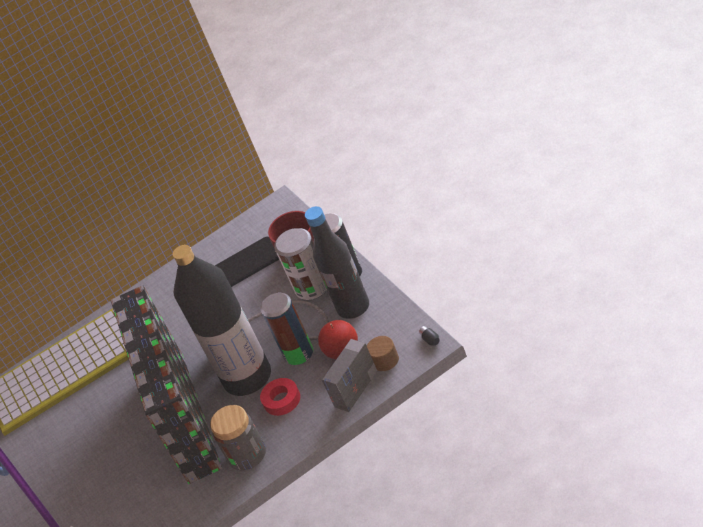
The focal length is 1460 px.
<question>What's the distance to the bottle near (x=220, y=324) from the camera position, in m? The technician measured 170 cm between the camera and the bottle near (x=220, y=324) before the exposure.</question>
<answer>1.7</answer>
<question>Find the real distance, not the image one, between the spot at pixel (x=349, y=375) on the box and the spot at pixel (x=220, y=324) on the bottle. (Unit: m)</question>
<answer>0.16</answer>
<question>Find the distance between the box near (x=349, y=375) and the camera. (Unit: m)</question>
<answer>1.71</answer>
